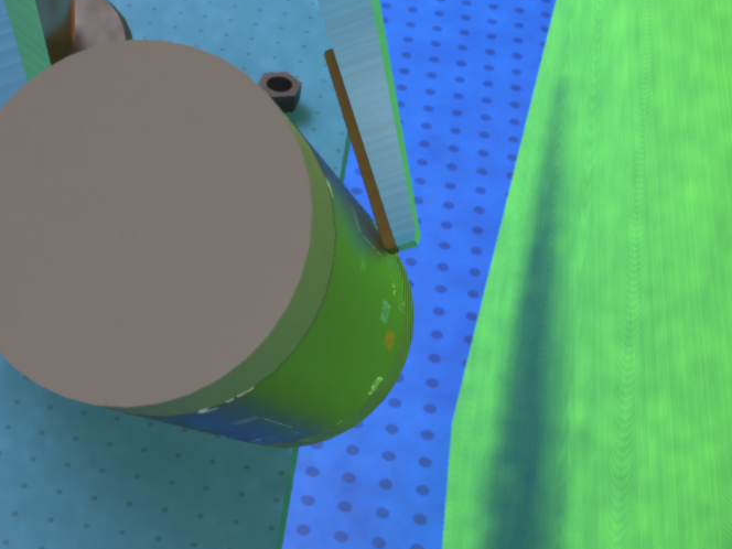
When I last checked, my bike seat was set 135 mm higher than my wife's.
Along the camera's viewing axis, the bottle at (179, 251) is 190 mm out.
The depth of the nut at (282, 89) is 773 mm.
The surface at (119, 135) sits 193 mm from the camera.
